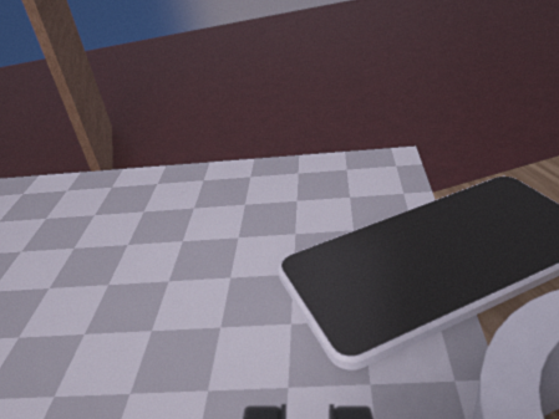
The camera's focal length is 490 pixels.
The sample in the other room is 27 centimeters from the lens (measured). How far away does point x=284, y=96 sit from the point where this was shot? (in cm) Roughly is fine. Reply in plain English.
Estimated at 283 centimeters.
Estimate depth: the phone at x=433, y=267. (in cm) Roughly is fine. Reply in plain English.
Its depth is about 24 centimeters.
